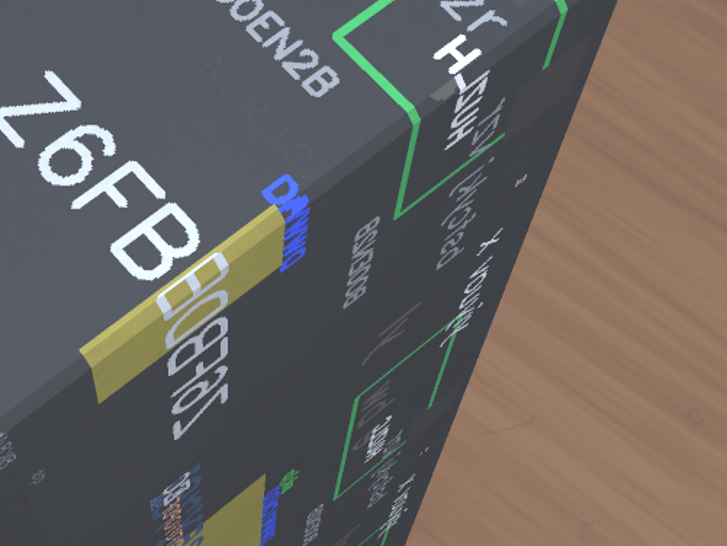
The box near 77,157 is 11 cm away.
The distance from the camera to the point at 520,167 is 14.3 cm.
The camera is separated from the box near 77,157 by 11 cm.
